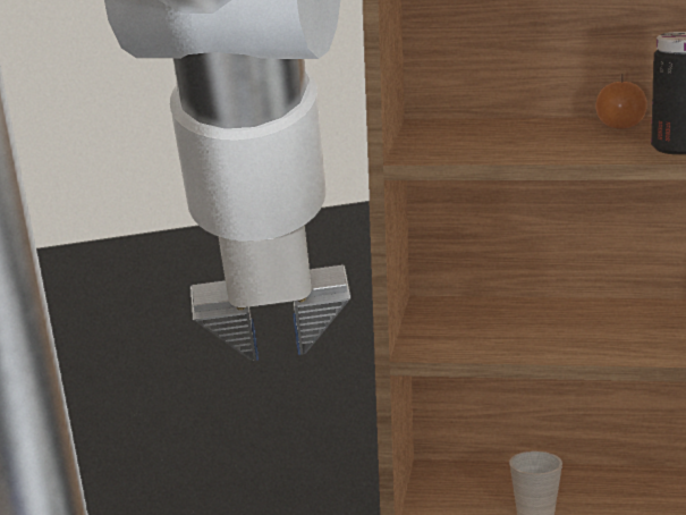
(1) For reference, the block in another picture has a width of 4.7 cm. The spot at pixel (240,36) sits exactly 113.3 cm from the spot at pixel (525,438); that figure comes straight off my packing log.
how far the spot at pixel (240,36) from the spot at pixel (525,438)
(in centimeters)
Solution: 113.3
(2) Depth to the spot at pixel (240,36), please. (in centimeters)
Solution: 51.5
